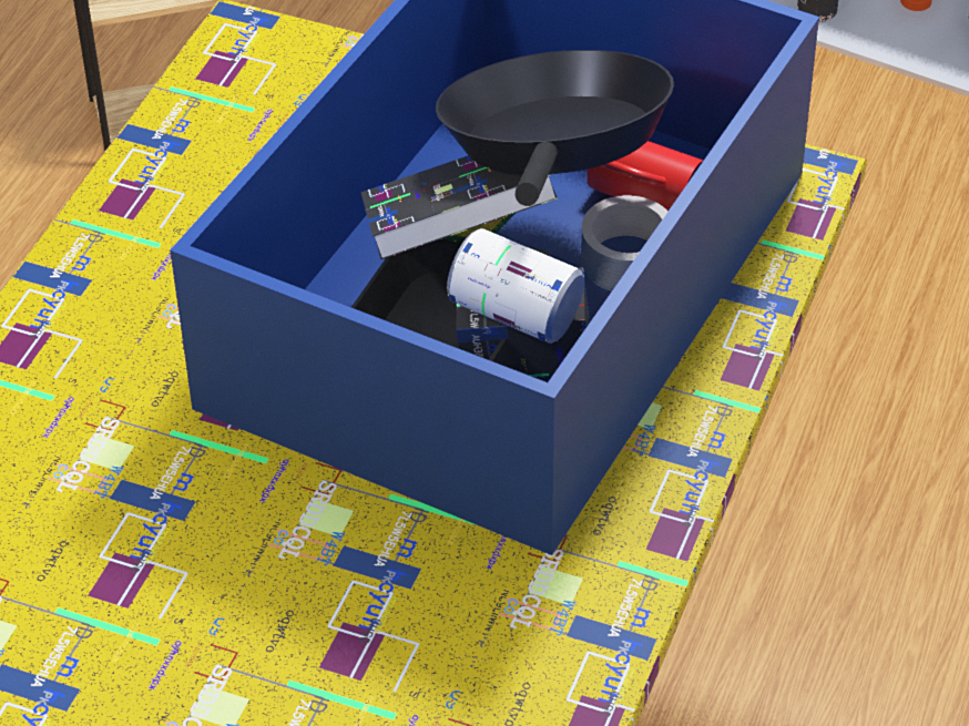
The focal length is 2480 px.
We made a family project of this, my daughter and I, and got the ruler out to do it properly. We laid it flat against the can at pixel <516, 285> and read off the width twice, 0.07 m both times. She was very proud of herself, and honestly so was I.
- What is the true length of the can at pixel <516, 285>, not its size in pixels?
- 0.12 m.
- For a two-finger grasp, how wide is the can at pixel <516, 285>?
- 0.07 m.
